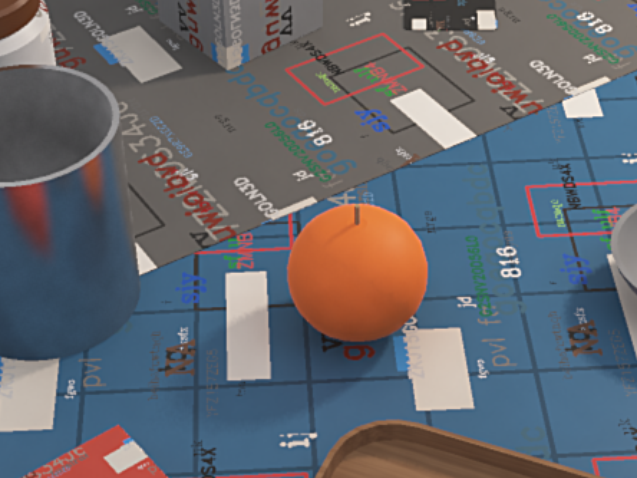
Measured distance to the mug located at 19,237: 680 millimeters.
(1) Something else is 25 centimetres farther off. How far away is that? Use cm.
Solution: 93 centimetres
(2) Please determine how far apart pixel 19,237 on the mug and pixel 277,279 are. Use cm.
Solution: about 14.1 centimetres
